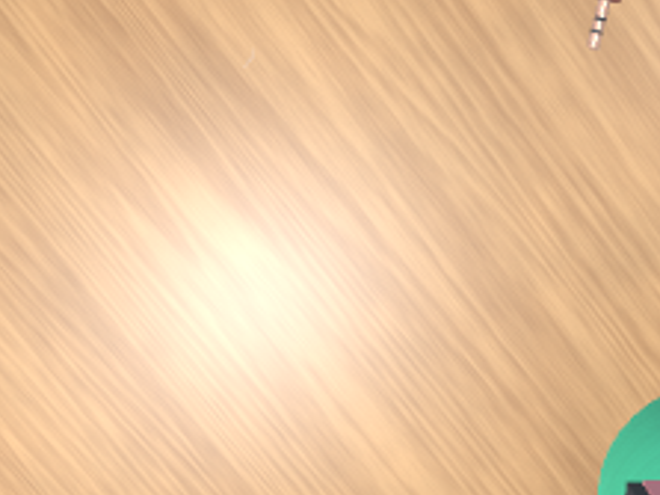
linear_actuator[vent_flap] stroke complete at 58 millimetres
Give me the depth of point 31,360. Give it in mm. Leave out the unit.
299
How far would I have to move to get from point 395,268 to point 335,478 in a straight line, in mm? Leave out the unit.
81
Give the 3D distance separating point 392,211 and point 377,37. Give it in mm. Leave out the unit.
54
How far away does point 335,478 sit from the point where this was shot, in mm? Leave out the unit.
270
